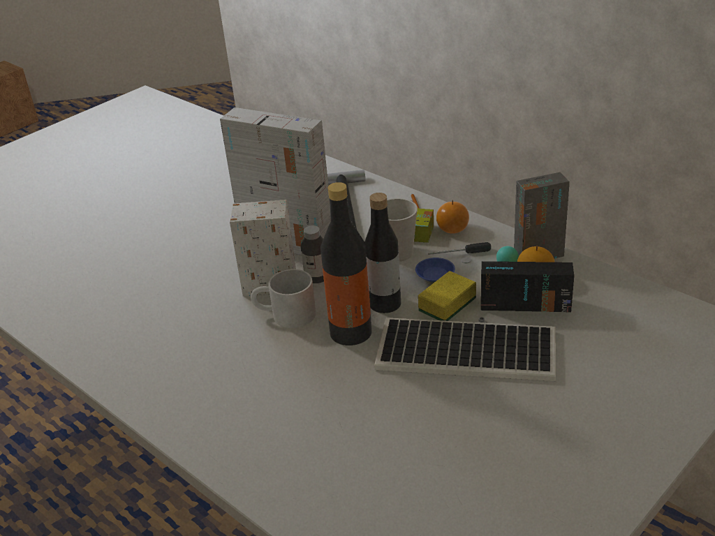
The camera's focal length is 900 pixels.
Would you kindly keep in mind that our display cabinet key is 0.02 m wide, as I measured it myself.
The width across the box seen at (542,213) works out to 0.1 m.
